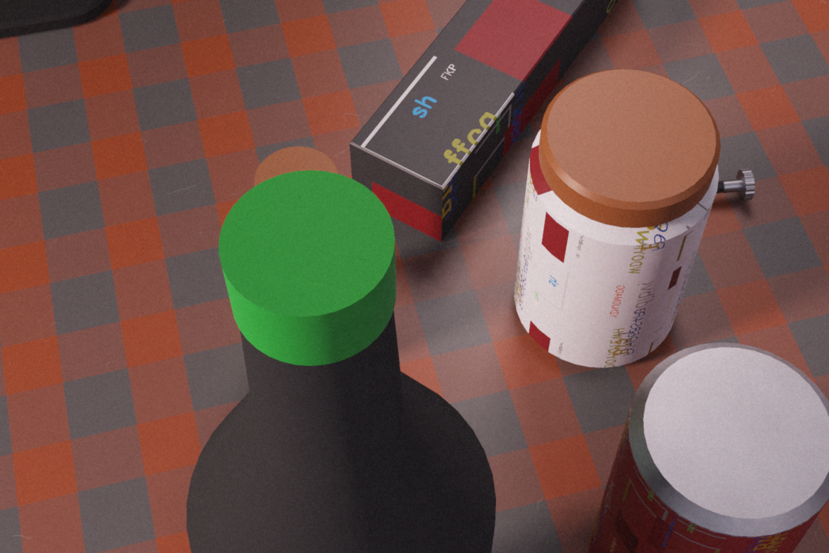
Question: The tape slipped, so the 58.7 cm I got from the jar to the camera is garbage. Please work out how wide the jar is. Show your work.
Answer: Distance from the camera: about 48.3 cm
Edge pixels: (526, 189), (698, 246)
Size in the image = sqrt((698 - 526)^2 + (246 - 189)^2) = 181 px
Focal length: about 1300 px
Actual size = distance from the camera * size in the image / focal length = 48.3 * 181 / 1300 = 6.7 cm
